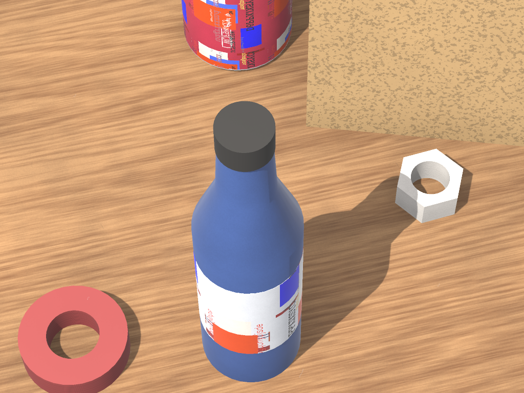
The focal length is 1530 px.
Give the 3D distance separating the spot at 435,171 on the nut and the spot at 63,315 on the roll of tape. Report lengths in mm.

254

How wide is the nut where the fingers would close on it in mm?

38

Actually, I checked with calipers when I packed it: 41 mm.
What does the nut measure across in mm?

41

